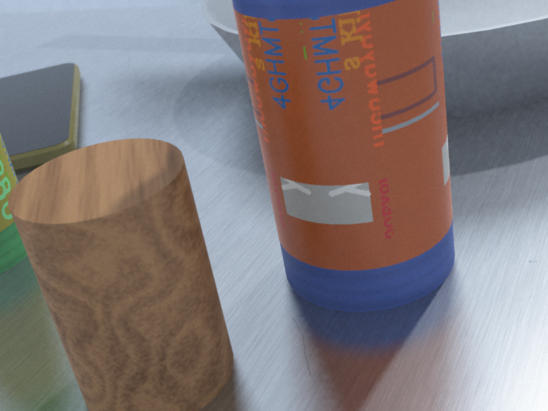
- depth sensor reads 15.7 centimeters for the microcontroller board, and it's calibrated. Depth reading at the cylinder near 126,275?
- 17.6 centimeters
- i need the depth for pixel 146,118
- 39.5 centimeters
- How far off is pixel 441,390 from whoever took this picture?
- 19.3 centimeters
